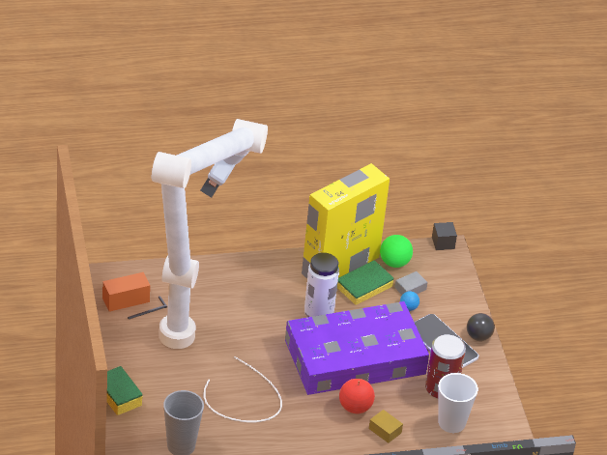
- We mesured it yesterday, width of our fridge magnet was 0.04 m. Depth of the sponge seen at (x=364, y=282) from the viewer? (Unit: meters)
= 4.87
